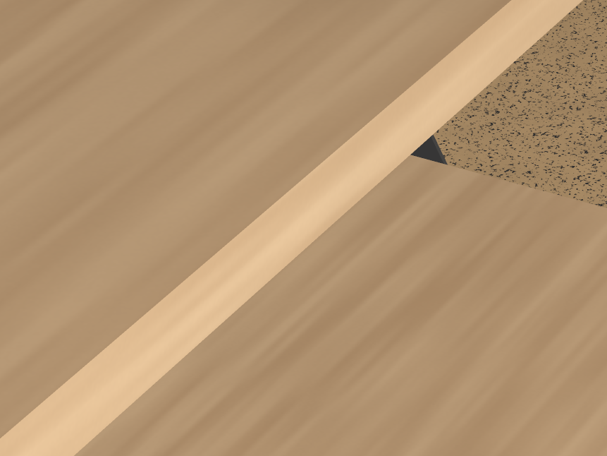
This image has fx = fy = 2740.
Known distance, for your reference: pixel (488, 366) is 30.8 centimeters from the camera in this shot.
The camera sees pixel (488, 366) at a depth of 30.8 centimeters.
